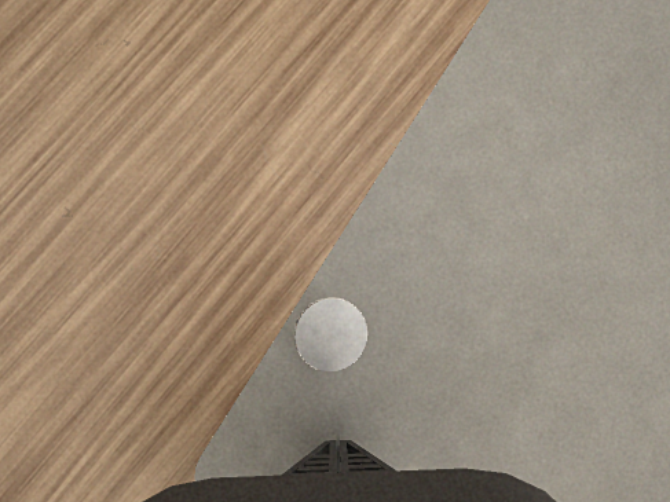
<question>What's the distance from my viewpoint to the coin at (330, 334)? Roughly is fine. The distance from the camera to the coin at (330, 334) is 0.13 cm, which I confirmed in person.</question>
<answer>That 0.13 cm doesn't fit this picture. I'd estimate 0.13 m.</answer>
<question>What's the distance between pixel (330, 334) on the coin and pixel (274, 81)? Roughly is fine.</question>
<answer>0.07 m</answer>
